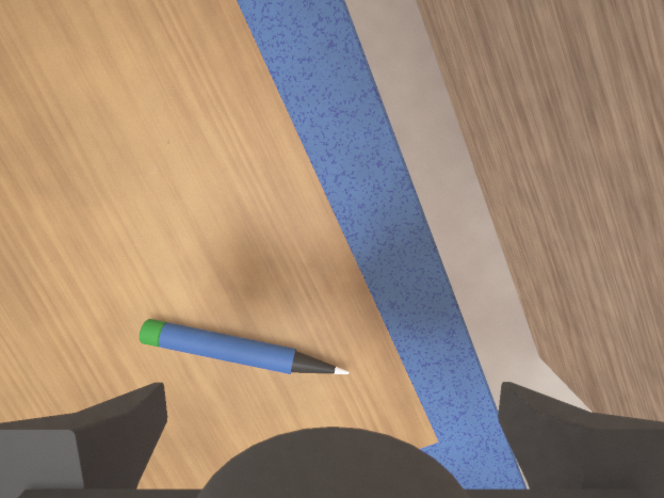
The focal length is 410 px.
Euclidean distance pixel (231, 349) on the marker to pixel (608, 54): 479 mm
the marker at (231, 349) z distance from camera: 236 mm
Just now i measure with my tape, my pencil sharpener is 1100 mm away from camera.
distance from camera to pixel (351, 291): 240 mm
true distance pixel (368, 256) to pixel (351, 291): 23 mm
